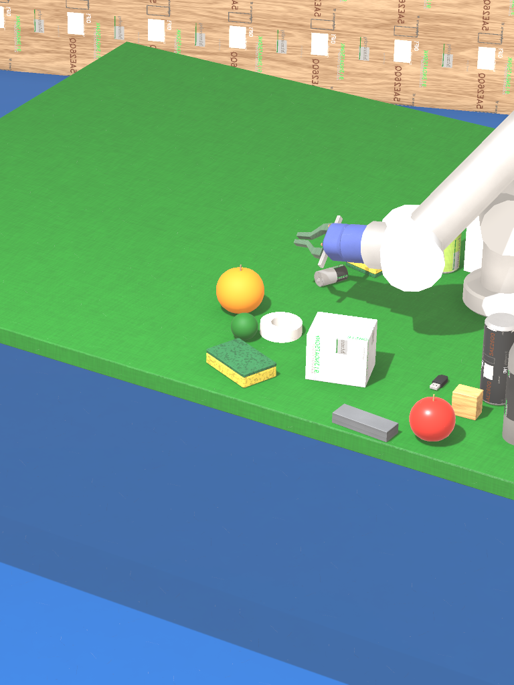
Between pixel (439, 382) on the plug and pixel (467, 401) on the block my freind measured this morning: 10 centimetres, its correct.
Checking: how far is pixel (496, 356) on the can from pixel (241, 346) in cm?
41 centimetres
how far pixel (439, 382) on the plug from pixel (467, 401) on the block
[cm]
10 centimetres
